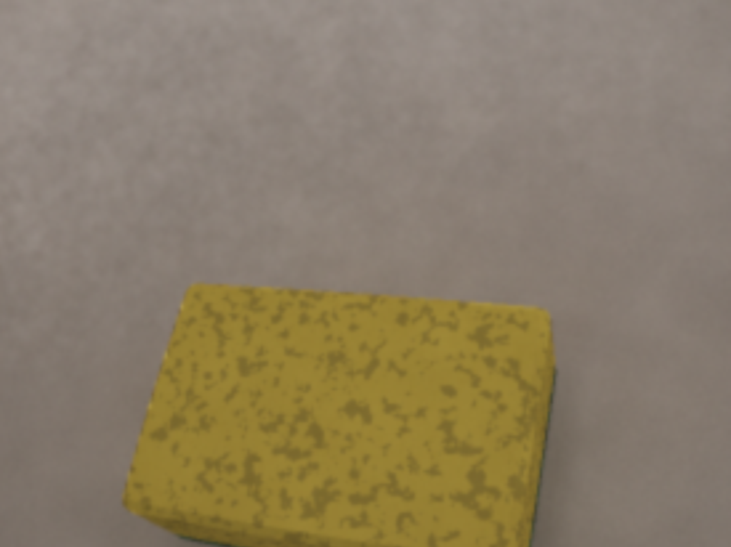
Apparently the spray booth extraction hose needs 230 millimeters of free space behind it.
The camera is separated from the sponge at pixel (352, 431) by 175 millimeters.
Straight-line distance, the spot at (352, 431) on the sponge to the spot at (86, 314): 121 millimeters.
